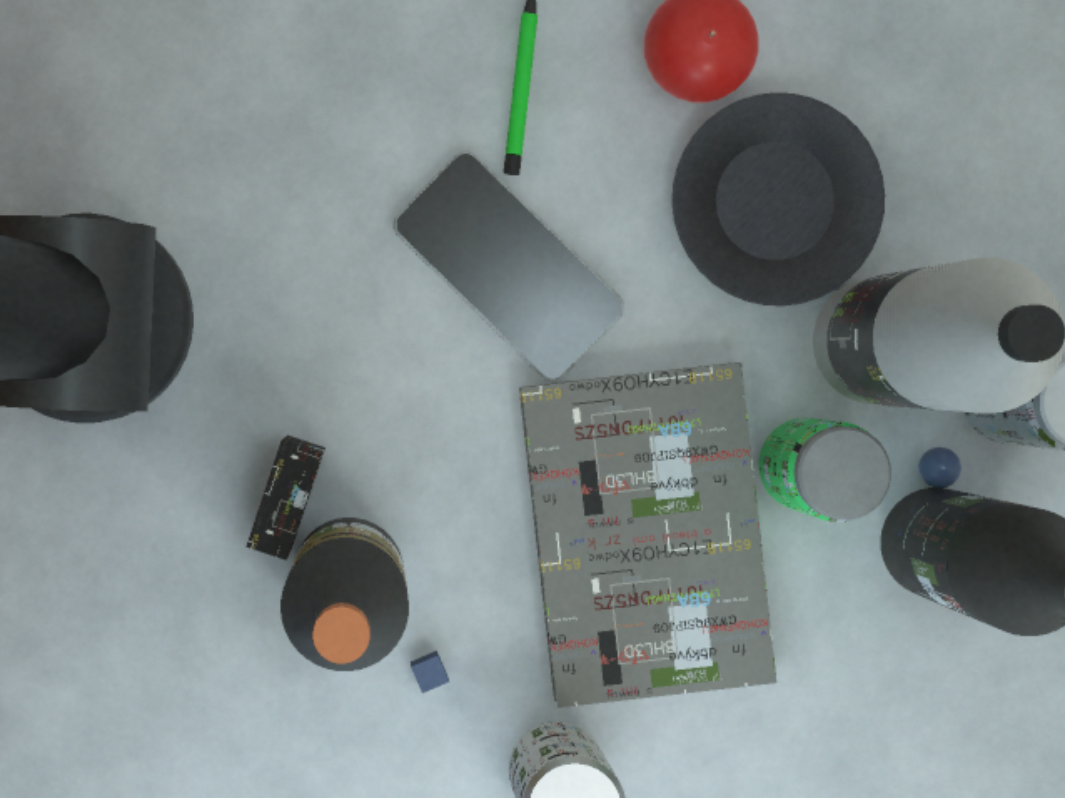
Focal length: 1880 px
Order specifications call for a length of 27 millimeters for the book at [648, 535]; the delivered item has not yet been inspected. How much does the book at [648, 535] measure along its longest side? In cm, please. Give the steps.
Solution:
Depth ≈ 126.6 cm
Opposite edges: (630, 374), (666, 694)
Span in pixels = √((666 − 630)² + (694 − 374)²) = 322 px
Physical span = depth × span in pixels / focal length = 126.6 × 322 / 1880 = 21.7 cm
